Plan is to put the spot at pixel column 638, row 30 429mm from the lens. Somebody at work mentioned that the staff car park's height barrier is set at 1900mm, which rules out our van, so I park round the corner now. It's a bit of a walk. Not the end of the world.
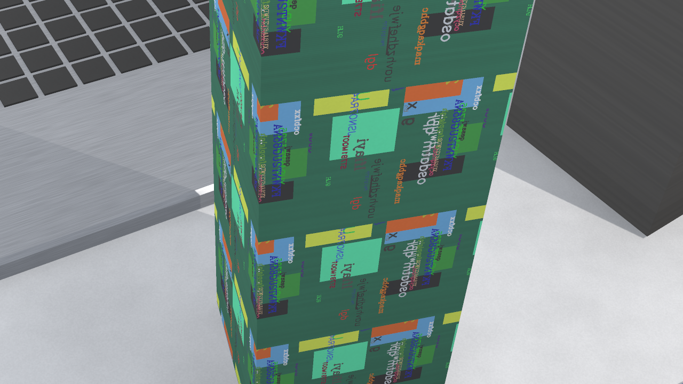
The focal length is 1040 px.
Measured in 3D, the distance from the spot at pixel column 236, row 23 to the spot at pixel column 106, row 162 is 195mm.
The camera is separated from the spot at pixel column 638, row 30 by 415mm.
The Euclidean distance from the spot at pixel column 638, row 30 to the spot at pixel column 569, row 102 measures 57mm.
